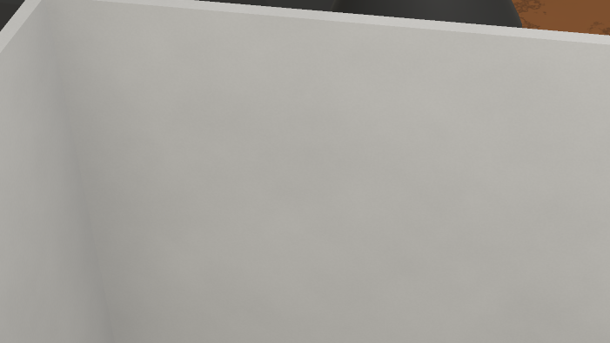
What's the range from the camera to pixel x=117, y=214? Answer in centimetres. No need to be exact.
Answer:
55
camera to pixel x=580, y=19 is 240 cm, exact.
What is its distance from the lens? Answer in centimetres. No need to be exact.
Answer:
240
